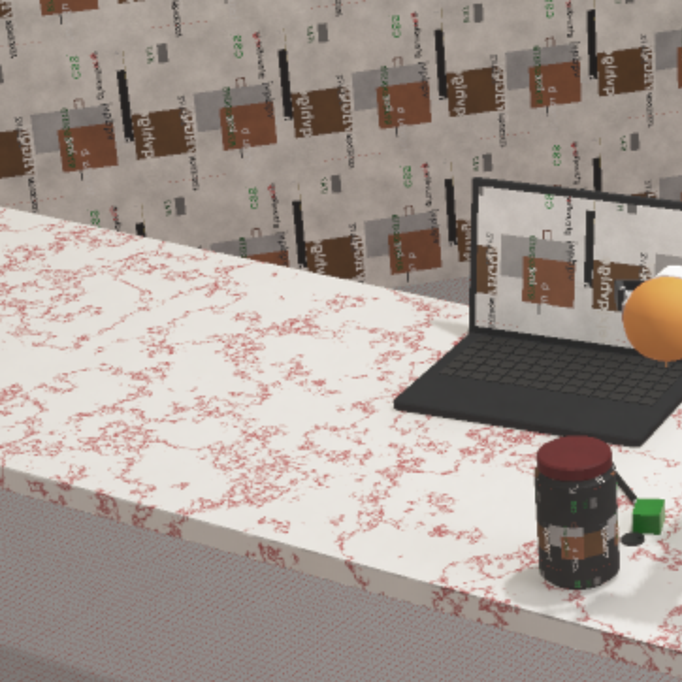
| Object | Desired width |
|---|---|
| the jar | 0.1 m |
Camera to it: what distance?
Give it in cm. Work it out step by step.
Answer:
Real size: about 7.6 cm
Opposite edges: (538, 514), (617, 510)
Size in the image = sqrt((617 - 538)^2 + (514 - 510)^2) = 79 px
Focal length: about 2680 px
Distance = focal length * real size / size in the image = 2680 * 7.6 / 79 = 257.8 cm
